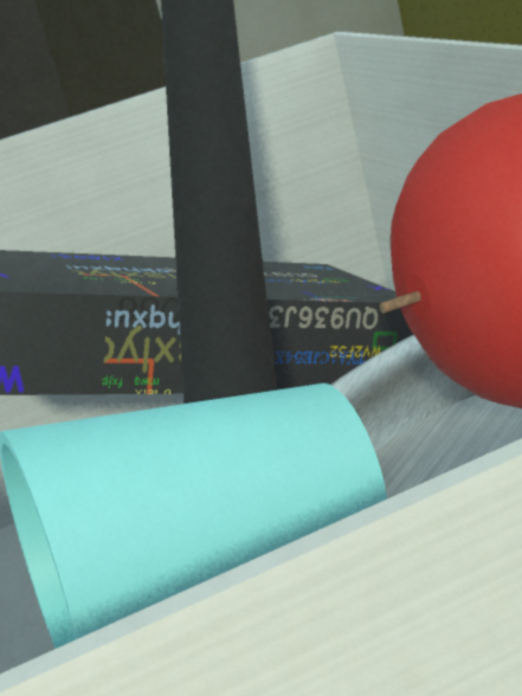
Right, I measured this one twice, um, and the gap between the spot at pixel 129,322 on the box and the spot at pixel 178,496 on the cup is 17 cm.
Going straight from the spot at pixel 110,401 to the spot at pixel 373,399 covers 21 cm.
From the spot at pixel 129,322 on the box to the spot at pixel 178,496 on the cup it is 17 cm.
